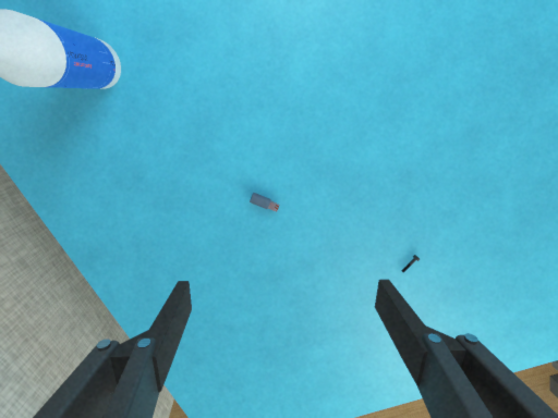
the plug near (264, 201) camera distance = 438 mm.
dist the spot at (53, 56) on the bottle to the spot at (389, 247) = 498 mm.
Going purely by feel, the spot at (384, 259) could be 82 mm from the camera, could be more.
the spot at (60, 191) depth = 431 mm.
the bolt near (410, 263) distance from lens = 501 mm.
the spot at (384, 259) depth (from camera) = 504 mm.
